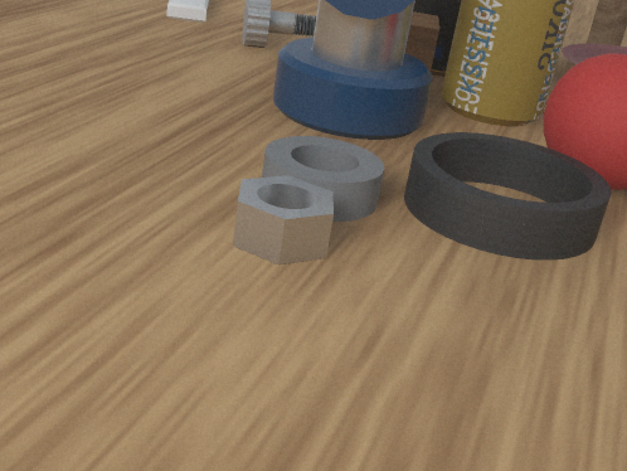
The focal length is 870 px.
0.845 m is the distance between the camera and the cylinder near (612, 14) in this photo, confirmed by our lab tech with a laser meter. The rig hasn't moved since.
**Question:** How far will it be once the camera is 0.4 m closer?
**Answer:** Going by the figure you gave, it's 0.445 m.

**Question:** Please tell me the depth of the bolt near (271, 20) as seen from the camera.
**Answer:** 0.672 m from the camera.

